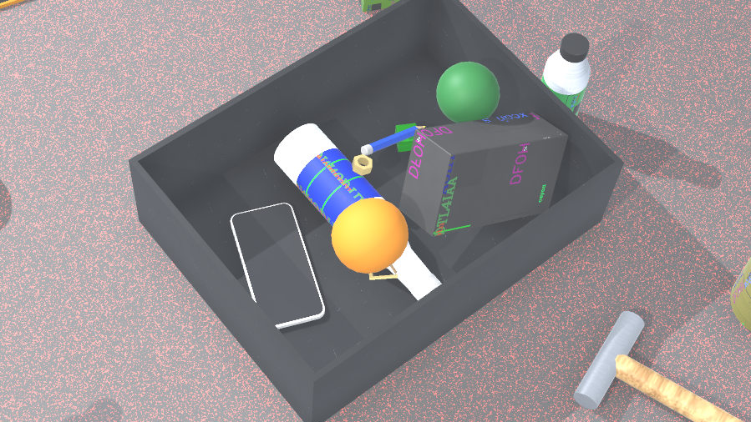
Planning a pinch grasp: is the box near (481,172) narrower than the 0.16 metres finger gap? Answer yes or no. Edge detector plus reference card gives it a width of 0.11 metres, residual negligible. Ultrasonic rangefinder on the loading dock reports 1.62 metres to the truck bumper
Yes
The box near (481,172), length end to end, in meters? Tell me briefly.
0.17 metres end to end.
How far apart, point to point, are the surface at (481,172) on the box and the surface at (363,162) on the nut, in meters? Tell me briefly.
0.14 metres
